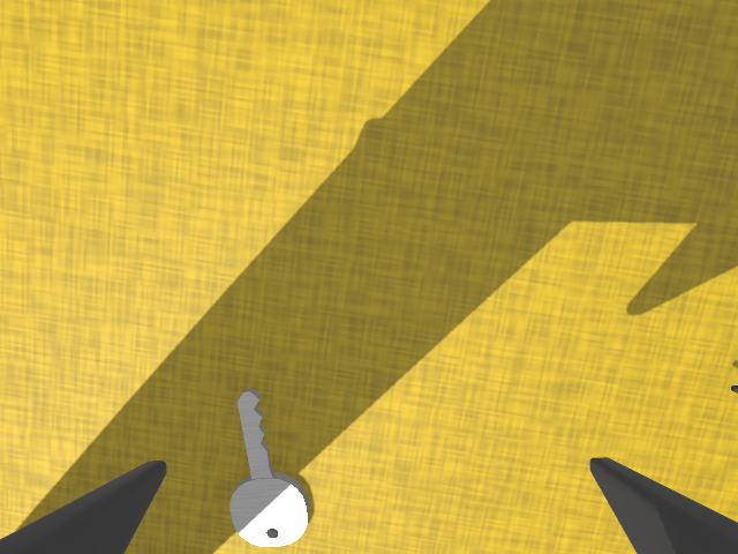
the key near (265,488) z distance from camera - 0.18 m
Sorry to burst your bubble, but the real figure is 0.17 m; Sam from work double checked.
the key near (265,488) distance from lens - 0.17 m
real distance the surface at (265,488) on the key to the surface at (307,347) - 0.05 m
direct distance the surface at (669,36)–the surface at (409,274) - 0.09 m
